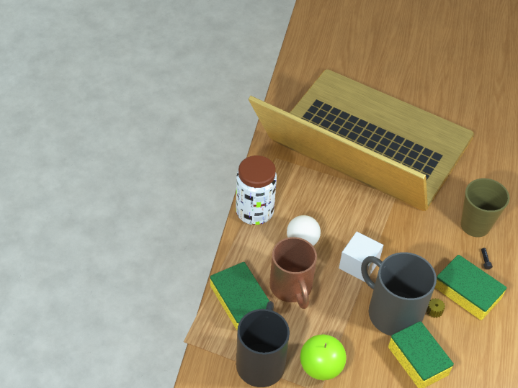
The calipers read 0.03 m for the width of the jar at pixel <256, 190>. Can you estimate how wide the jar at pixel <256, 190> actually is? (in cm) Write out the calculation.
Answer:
Actual size = 3.0 cm (from the question)
No estimate is needed, so the answer is 3.0 cm.
